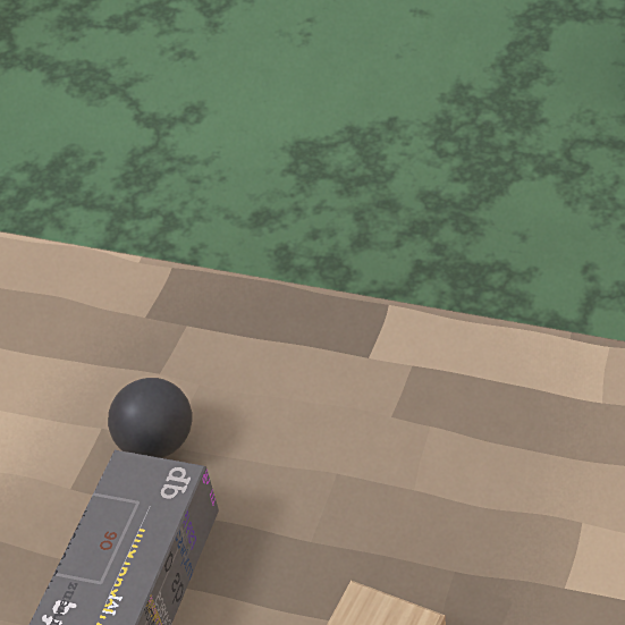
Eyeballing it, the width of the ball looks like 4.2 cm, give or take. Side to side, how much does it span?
3.9 cm
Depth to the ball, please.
68.5 cm
